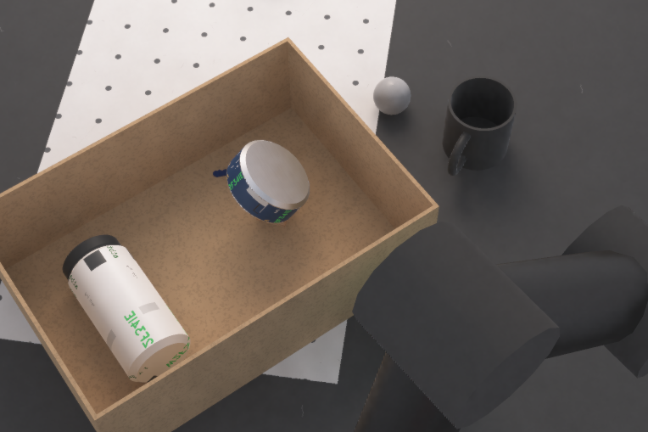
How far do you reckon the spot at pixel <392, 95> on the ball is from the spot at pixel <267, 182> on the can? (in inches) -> approx. 8 inches
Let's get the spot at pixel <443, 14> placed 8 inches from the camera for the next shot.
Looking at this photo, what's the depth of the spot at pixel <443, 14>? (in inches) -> approx. 54 inches
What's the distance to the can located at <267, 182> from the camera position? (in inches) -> approx. 44 inches
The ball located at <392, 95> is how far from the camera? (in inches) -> approx. 49 inches
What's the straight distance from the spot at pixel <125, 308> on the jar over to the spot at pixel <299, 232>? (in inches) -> approx. 9 inches
